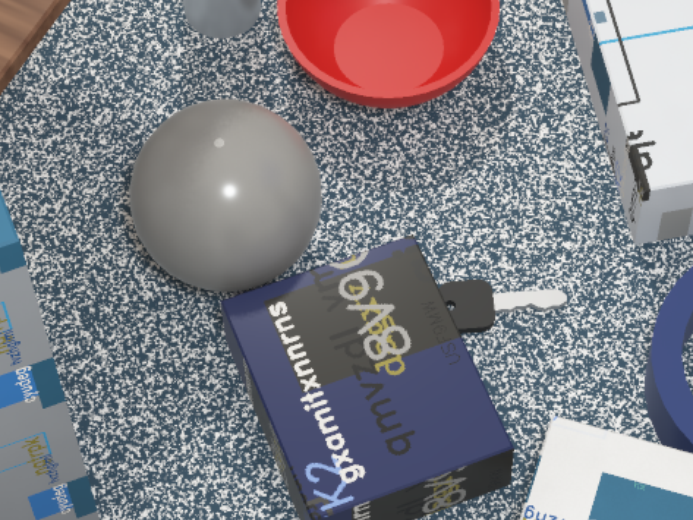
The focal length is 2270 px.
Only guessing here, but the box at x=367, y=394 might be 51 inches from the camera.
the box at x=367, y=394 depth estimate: 29.6 inches
